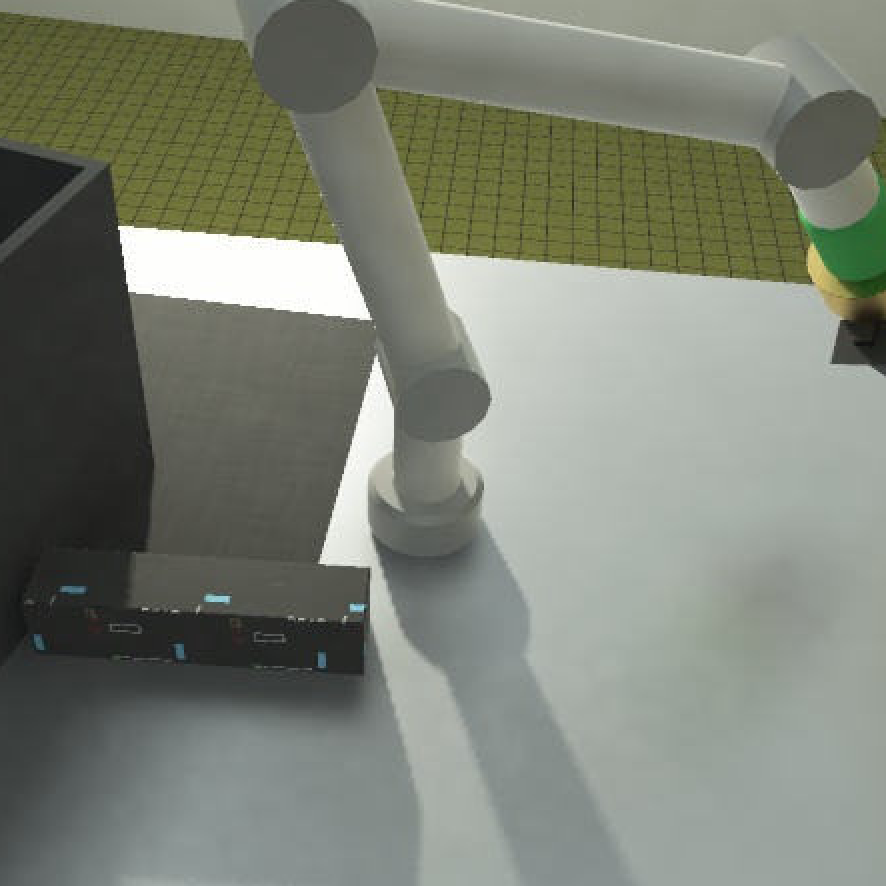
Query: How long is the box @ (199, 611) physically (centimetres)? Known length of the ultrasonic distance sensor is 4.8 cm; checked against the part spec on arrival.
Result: 18.2 cm
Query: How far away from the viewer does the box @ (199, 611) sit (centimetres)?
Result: 65.6 cm
